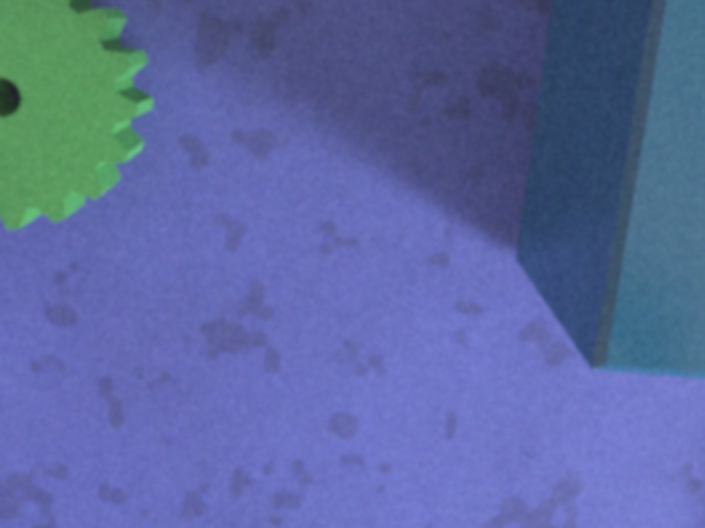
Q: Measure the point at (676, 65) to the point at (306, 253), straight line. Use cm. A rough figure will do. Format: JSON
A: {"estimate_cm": 8}
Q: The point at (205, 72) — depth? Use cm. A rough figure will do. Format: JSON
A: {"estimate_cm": 17}
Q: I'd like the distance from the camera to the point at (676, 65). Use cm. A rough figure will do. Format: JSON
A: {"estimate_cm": 12}
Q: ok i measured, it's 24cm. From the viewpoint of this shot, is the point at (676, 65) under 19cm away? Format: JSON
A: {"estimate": false}
